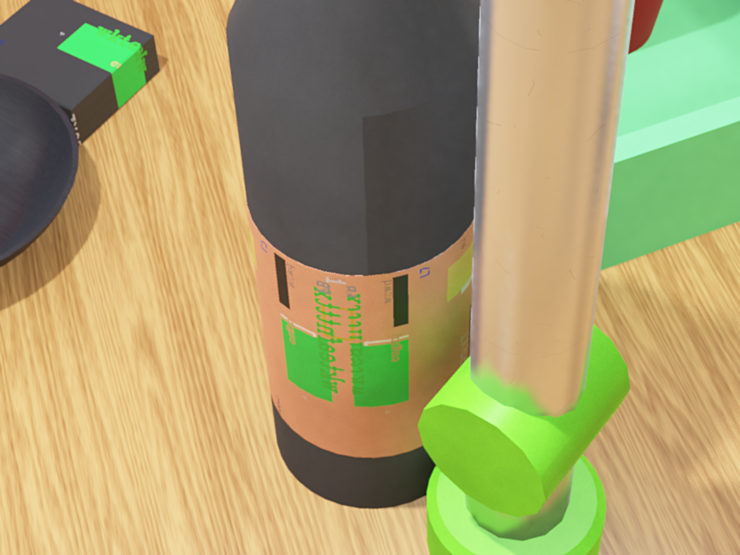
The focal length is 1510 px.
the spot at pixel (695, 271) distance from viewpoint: 28.9 inches
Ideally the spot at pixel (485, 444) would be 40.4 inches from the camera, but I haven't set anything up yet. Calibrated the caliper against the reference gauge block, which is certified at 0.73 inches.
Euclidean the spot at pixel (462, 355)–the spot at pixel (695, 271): 7.2 inches
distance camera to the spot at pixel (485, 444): 21.3 inches
